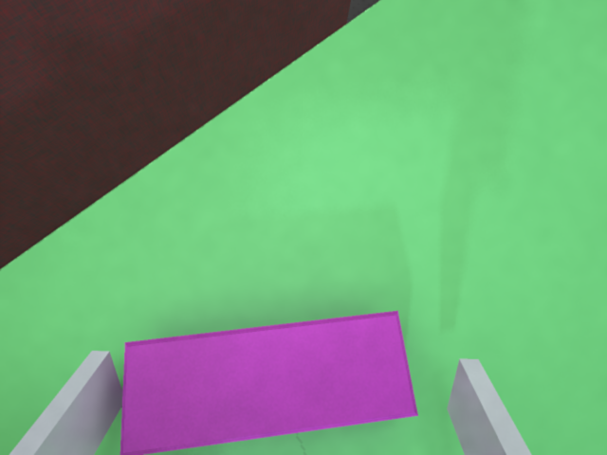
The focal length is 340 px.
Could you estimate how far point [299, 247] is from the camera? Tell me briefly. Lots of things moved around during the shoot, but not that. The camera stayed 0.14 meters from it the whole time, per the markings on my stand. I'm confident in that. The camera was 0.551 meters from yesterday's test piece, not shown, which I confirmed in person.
The camera sees point [299, 247] at a depth of 0.14 meters.
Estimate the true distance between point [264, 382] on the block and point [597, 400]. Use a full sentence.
A string stretched from point [264, 382] on the block to point [597, 400] would measure 0.125 meters.
